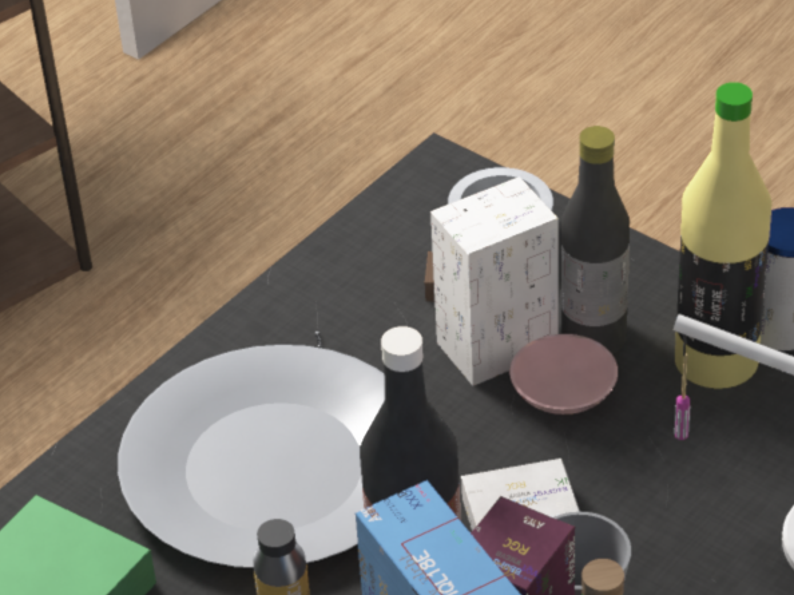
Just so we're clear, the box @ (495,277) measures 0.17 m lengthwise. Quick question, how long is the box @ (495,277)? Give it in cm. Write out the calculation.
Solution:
True span ≈ 17.0 cm (given)
Answer: 17.0 cm
